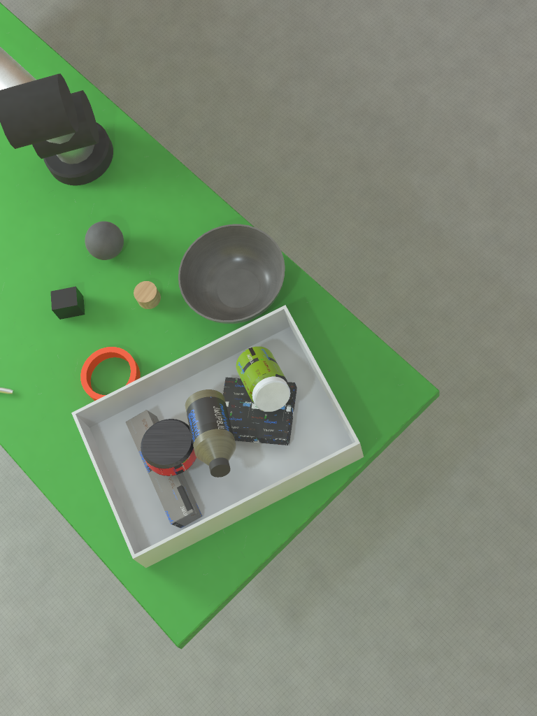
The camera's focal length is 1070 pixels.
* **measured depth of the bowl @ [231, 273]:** 182 cm
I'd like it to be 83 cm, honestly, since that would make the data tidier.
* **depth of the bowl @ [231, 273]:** 182 cm
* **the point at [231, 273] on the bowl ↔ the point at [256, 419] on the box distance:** 28 cm
